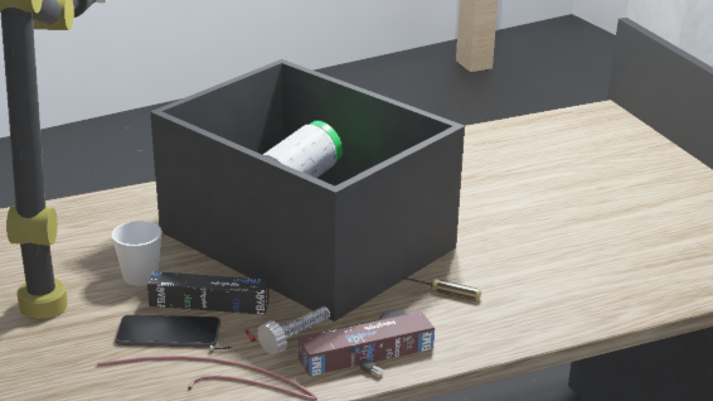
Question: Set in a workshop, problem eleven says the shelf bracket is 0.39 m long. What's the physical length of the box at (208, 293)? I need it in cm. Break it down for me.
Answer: Depth: about 189.8 cm
Edge pixels: (147, 288), (269, 297)
Size in the image = sqrt((269 - 147)^2 + (297 - 288)^2) = 122 px
Focal length: about 1250 px
Real size = depth * size in the image / focal length = 189.8 * 122 / 1250 = 18.5 cm
